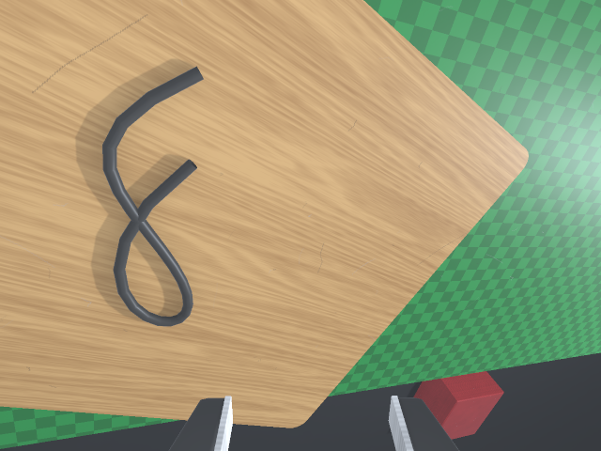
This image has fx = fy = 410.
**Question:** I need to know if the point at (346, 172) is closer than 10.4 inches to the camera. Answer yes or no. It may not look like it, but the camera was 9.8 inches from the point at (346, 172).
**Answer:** yes

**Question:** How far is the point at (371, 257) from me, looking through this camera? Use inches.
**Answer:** 11.7

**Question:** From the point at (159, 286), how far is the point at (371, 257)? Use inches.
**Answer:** 5.7

